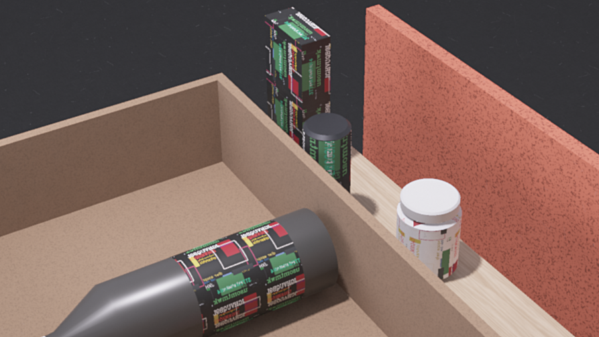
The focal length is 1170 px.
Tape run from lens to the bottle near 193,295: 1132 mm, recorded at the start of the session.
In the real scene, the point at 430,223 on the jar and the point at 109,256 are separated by 359 mm, point to point.
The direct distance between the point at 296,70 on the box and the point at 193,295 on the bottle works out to 323 mm.
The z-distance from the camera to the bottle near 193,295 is 1132 mm.
